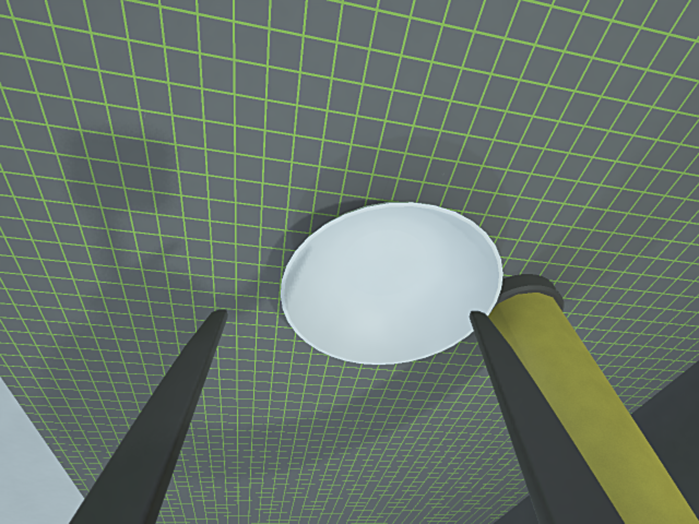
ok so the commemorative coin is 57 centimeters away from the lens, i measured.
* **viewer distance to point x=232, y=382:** 46.8 centimeters
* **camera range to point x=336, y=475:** 66.2 centimeters
